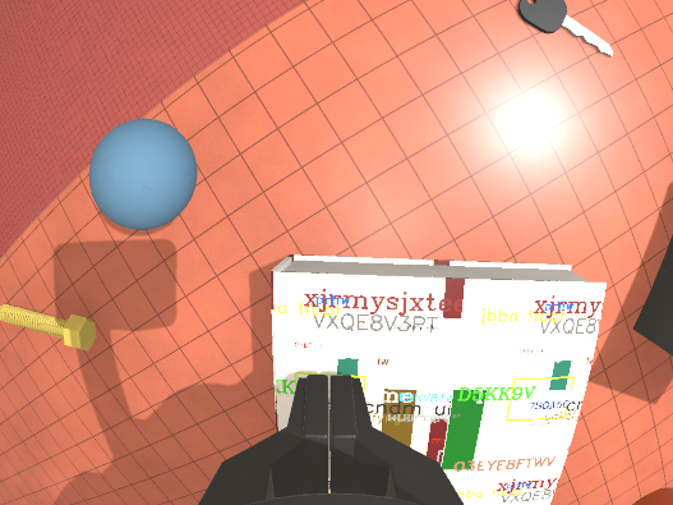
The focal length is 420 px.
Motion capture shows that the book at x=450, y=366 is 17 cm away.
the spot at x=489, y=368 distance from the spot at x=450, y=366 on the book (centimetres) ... 2
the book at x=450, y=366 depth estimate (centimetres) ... 17
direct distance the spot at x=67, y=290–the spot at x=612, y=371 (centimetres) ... 33
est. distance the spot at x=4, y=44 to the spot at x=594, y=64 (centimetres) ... 187
